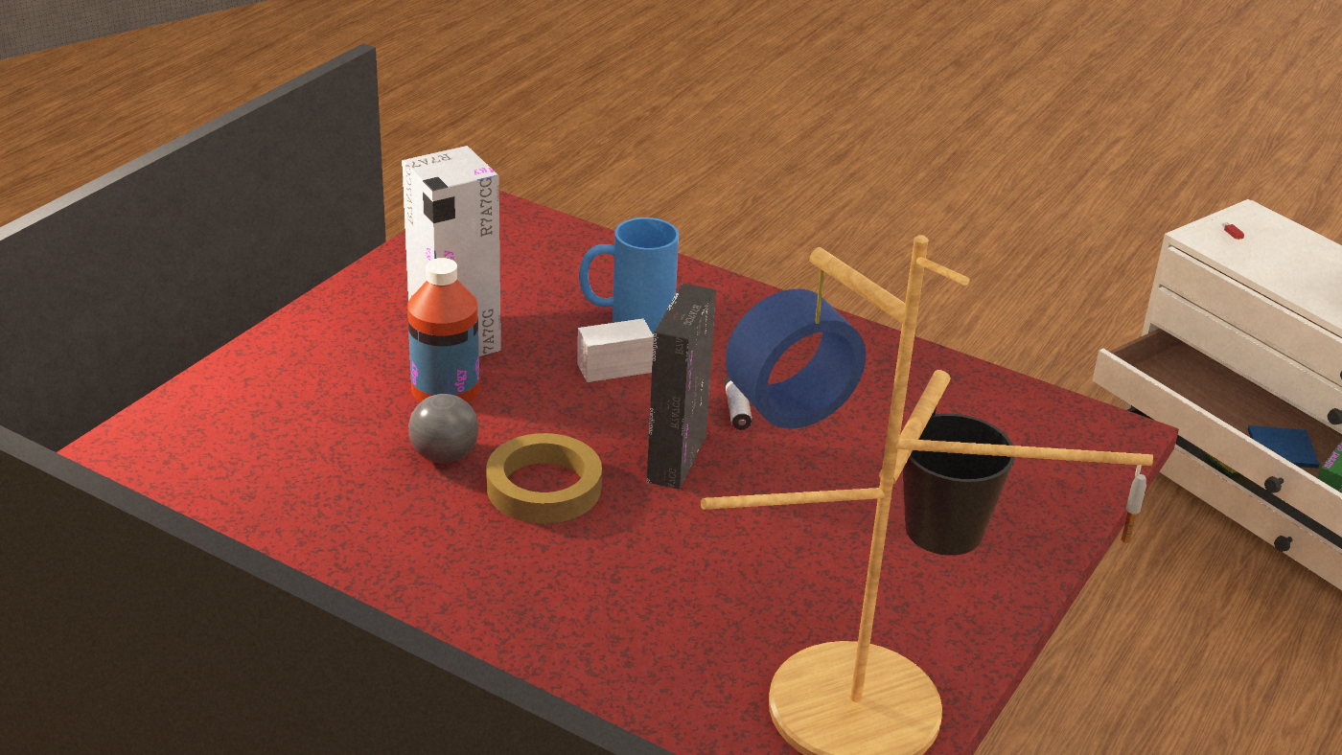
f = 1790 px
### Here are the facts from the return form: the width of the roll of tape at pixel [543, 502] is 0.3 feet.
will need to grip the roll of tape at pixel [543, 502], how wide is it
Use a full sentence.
The physical width of the roll of tape at pixel [543, 502] comes out to 0.3 feet.

